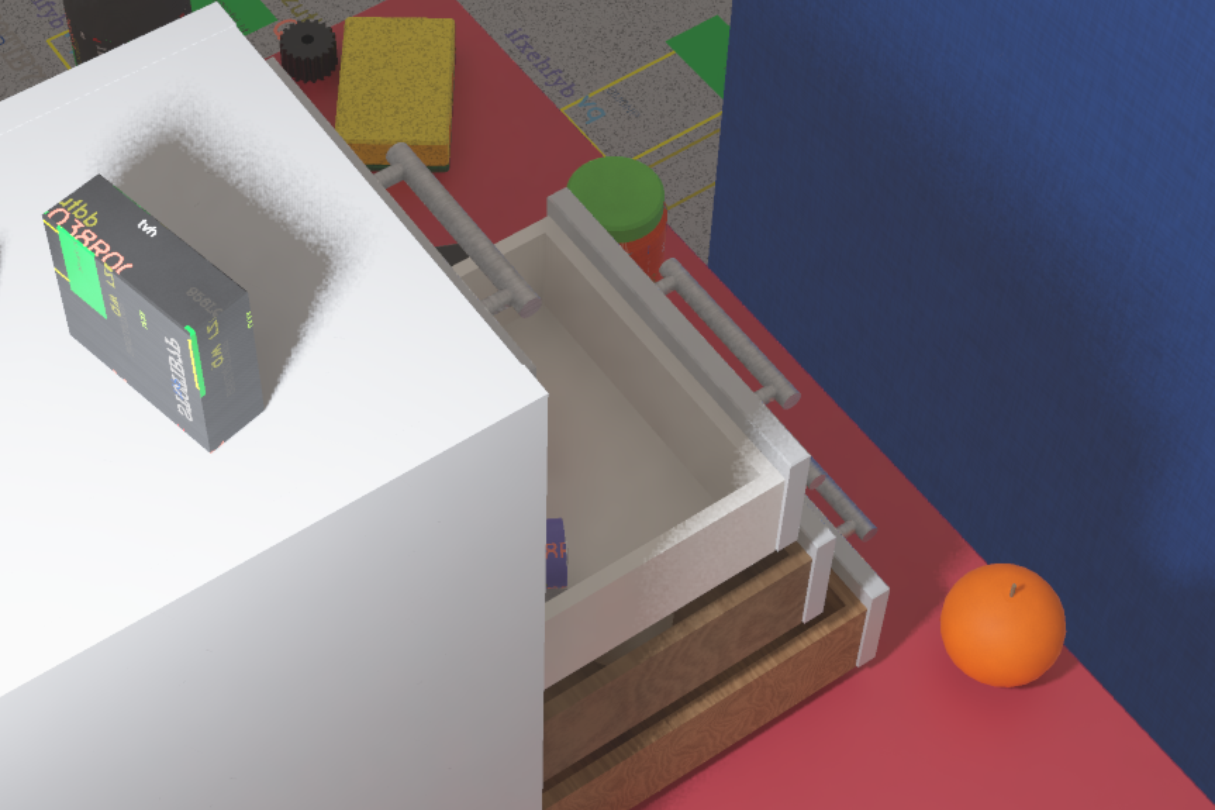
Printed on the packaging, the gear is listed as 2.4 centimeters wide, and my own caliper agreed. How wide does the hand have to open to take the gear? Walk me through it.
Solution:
True span ~ 2.4 cm (given)
Answer: 2.4 cm
